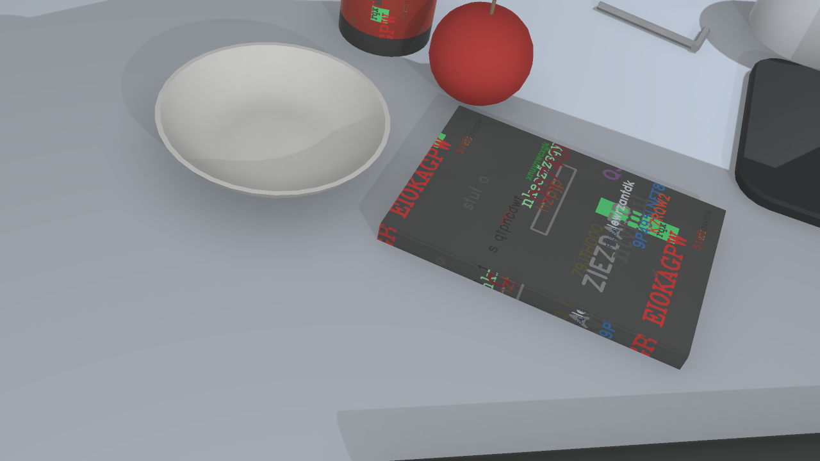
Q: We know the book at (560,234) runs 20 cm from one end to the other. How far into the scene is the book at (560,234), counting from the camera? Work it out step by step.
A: Real size ≈ 20.0 cm (your figure)
Edge pixels: (417, 167), (705, 291)
Size in pixels = √((705 - 417)² + (291 - 167)²) = 314 px
Focal length ≈ 870 px
Distance from the camera = focal length × real size / size in pixels = 870 × 20.0 / 314 = 55.4 cm
